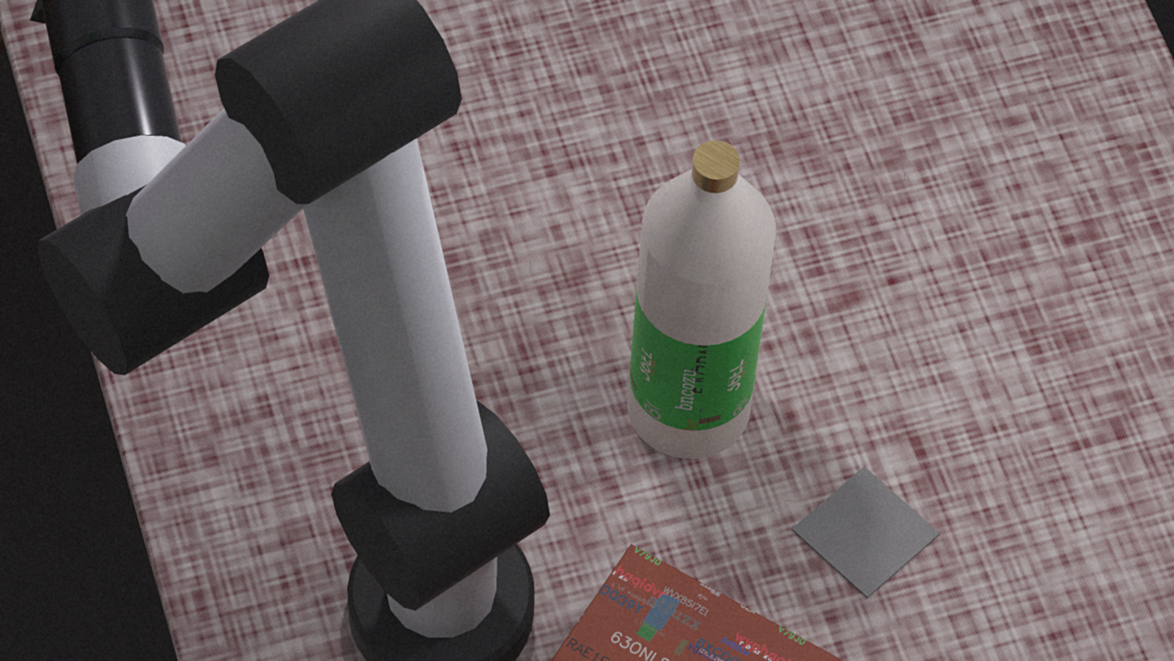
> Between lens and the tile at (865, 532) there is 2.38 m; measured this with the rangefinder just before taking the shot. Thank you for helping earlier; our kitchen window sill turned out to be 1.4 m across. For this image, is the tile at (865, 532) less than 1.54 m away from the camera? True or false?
False.
